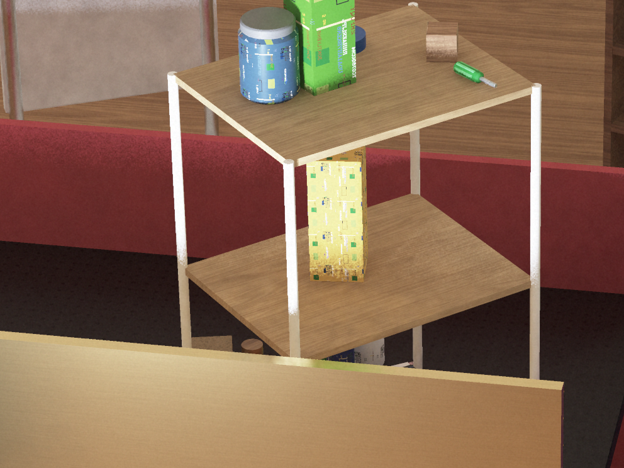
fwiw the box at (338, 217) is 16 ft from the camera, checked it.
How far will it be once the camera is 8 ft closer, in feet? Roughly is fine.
8 ft.
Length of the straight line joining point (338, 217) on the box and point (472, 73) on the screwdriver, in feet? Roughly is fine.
Approximately 1 ft.
